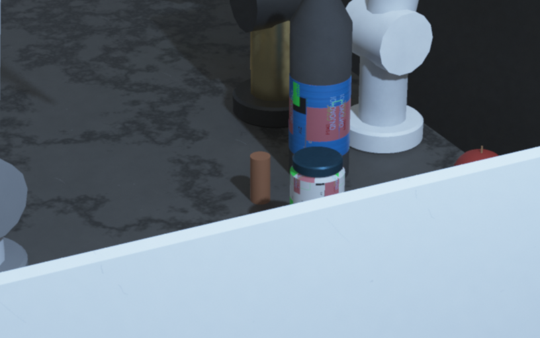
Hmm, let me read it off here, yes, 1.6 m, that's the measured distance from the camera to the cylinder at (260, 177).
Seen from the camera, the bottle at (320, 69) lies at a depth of 1.59 m.
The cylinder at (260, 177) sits 1.6 m from the camera.
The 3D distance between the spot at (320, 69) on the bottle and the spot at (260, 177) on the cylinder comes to 0.13 m.
